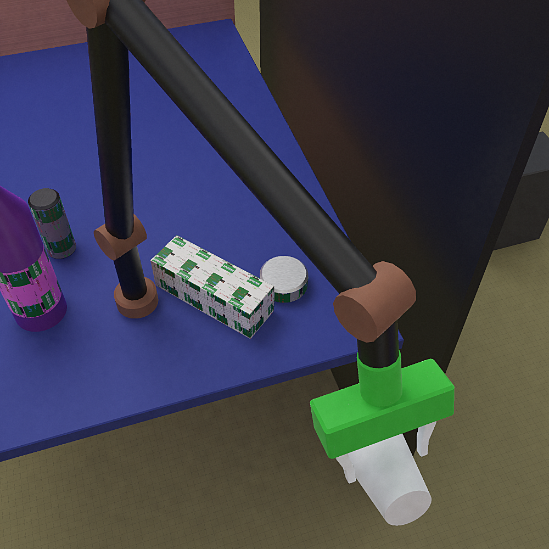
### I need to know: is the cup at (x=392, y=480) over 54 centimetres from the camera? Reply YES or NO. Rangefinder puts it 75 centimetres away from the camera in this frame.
YES

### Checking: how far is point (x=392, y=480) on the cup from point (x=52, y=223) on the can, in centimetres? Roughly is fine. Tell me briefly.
Straight-line distance, point (x=392, y=480) on the cup to point (x=52, y=223) on the can: 72 centimetres.

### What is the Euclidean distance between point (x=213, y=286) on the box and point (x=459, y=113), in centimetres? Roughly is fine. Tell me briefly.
From point (x=213, y=286) on the box to point (x=459, y=113) it is 46 centimetres.

